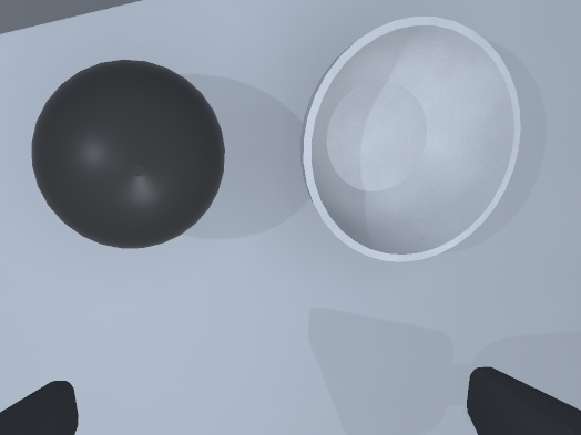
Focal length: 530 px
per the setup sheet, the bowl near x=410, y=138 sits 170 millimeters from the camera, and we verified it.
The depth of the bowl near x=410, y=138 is 170 millimeters.
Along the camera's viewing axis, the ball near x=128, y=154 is 102 millimeters out.
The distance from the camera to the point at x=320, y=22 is 154 millimeters.
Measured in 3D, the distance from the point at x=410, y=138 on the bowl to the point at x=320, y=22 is 46 millimeters.
